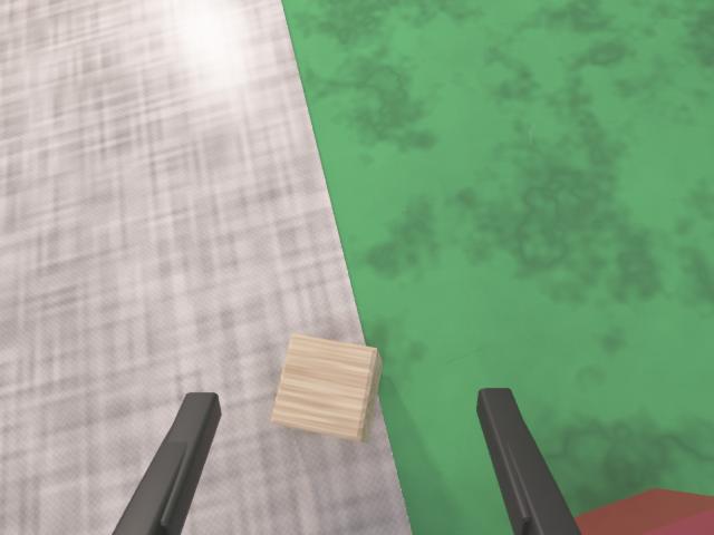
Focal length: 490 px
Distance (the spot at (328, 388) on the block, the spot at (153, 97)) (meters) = 0.19
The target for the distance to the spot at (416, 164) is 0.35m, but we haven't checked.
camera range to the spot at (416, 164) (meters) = 0.23
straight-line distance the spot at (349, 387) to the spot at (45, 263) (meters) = 0.16
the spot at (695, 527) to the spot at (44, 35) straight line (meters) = 0.37
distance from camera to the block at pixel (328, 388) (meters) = 0.16
